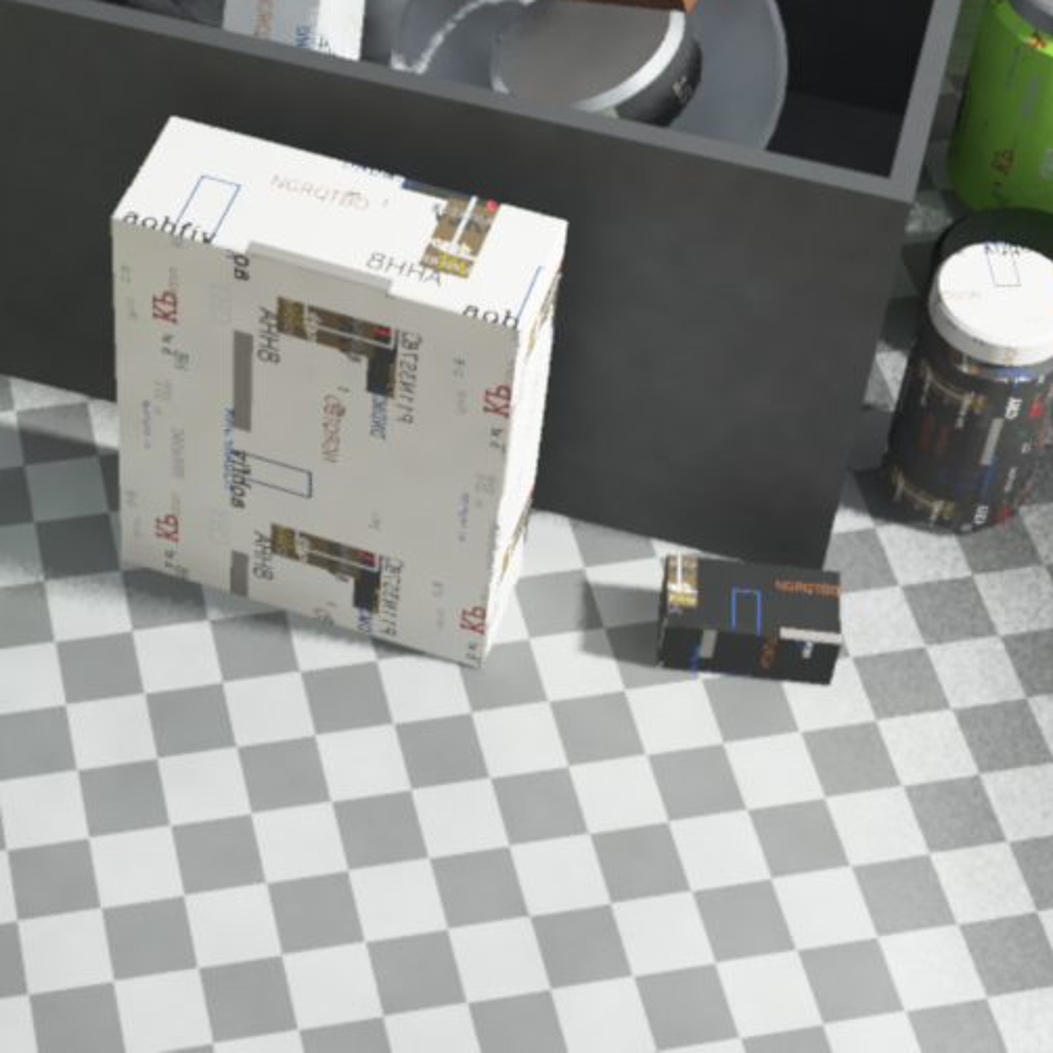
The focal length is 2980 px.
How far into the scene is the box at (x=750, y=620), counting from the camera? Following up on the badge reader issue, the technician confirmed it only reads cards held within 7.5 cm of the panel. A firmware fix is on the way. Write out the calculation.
True span ≈ 4.4 cm
Edge pixels: (744, 674), (756, 564)
Apparent span = √((756 − 744)² + (674 − 564)²) = 111 px
Distance = focal length × true span ÷ apparent span = 2980 × 4.4 ÷ 111 = 118.1 cm
